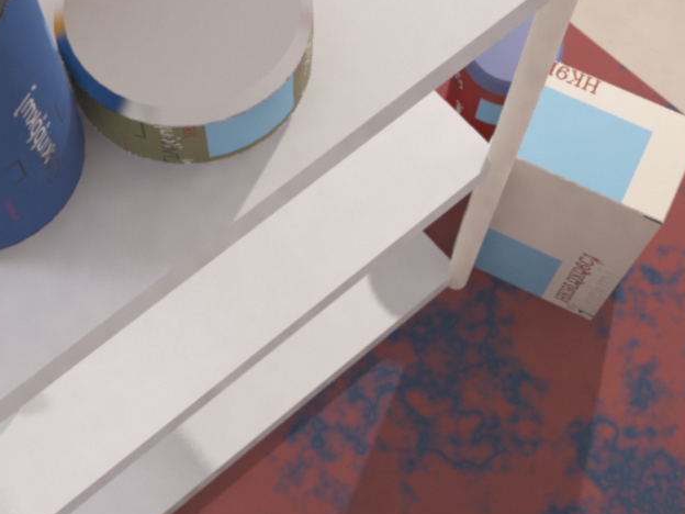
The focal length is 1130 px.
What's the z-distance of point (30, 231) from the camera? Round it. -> About 0.36 meters.
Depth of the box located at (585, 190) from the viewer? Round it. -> About 0.58 meters.
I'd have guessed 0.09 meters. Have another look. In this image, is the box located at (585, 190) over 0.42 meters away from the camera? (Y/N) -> Y.
